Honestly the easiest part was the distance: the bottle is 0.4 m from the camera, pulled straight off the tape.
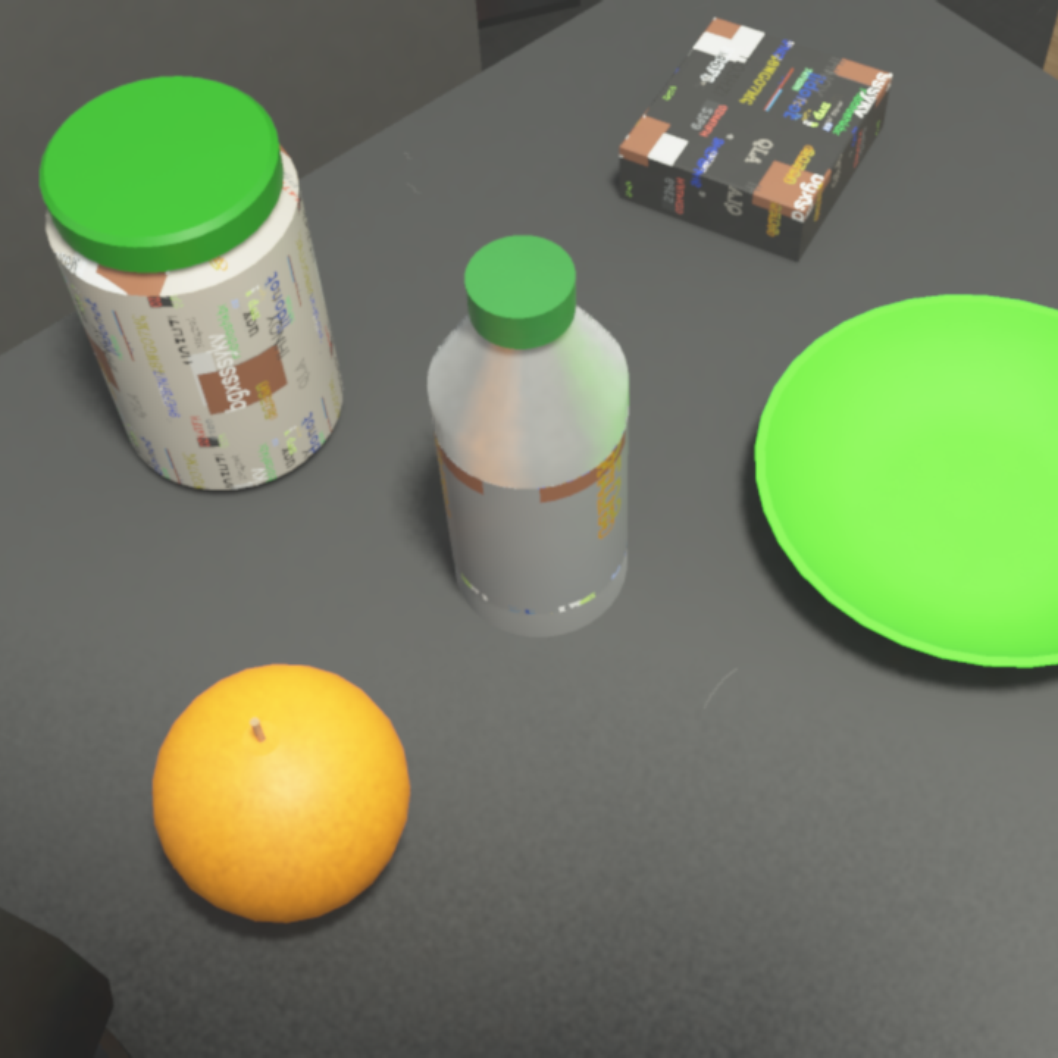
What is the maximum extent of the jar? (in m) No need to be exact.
0.12 m
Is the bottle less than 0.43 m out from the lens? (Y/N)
Y
